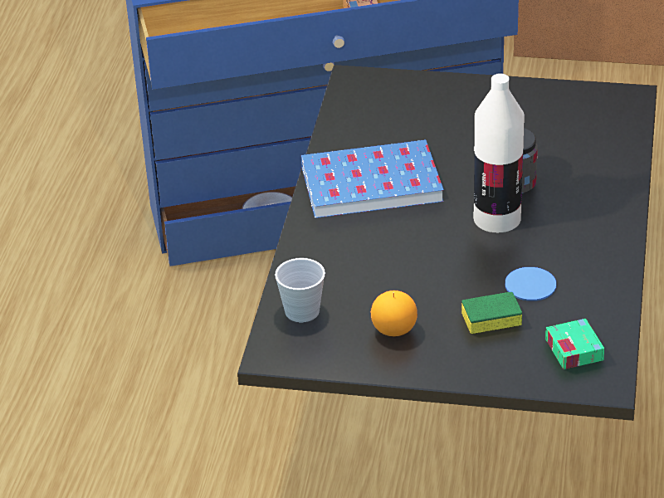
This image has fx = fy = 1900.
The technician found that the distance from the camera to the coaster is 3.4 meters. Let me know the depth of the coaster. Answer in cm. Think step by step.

Distance from the camera ≈ 340.0 cm, as given
No estimate is needed, so the answer is 340.0 cm.
